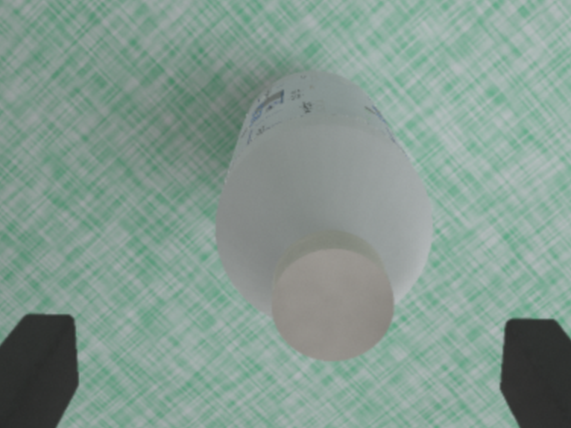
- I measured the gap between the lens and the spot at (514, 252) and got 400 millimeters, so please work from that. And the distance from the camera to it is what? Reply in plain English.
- Using the given value, 400 millimeters.
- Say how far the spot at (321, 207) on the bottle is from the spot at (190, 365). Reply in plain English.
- It comes to 231 millimeters.
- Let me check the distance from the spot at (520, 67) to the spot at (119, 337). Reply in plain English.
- It comes to 261 millimeters.
